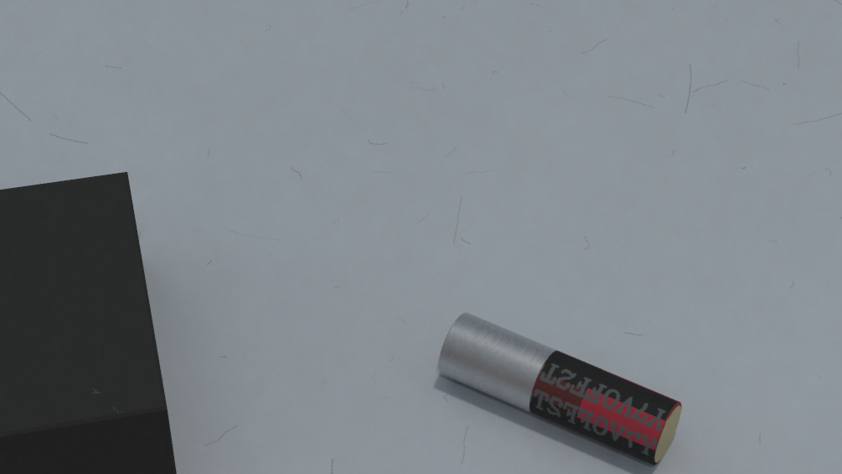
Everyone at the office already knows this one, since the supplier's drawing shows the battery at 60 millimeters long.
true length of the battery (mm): 60
